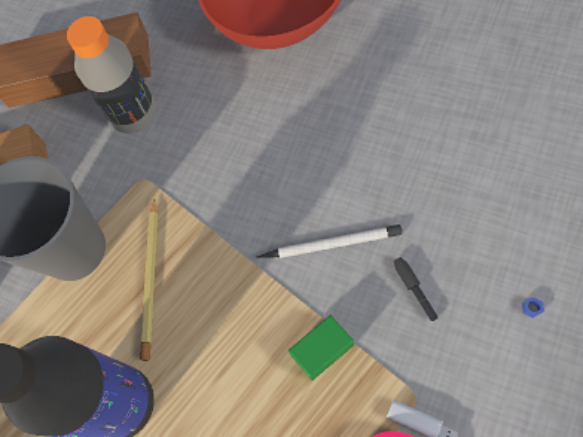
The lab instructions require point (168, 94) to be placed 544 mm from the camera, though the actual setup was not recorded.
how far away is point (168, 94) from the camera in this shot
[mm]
548 mm
